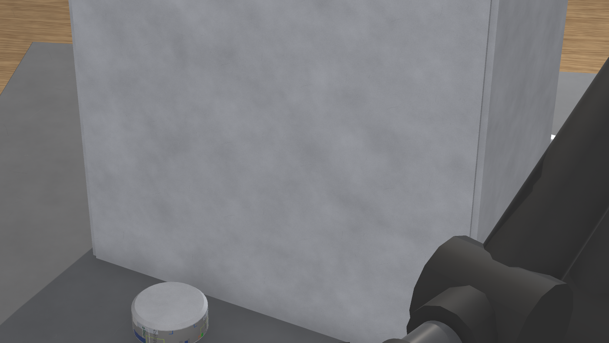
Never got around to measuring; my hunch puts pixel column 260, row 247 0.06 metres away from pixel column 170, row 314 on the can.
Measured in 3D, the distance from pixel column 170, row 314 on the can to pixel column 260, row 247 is 0.12 metres.
